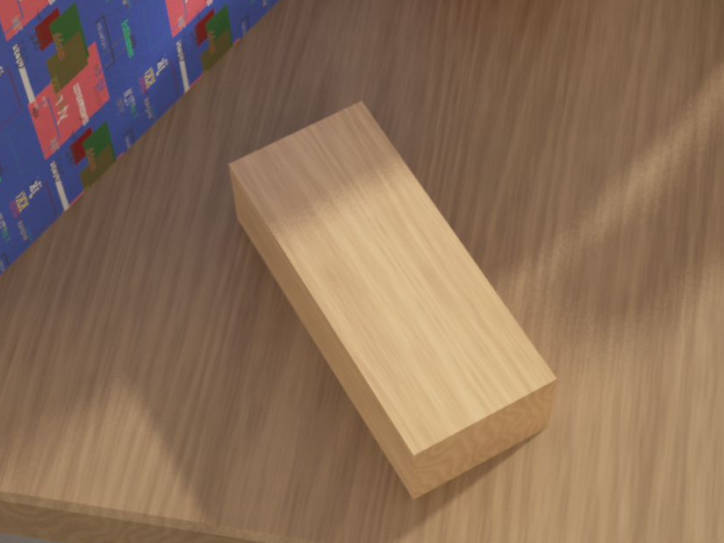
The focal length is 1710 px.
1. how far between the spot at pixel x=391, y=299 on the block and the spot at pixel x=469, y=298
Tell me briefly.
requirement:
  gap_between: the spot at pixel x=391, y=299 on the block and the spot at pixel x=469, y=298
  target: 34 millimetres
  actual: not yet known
Estimated: 21 millimetres.
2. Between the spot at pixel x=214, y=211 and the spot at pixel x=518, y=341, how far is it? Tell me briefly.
Around 109 millimetres, point to point.
